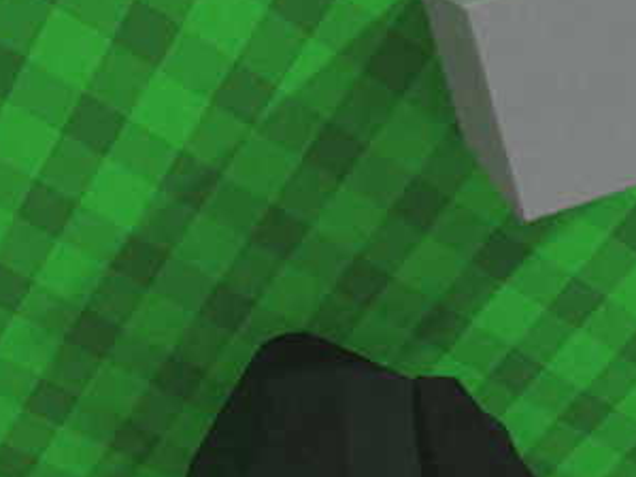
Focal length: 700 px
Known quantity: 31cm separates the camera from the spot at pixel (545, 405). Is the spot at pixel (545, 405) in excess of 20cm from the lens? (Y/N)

Y

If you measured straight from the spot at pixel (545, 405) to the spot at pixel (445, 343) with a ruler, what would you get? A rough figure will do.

6cm

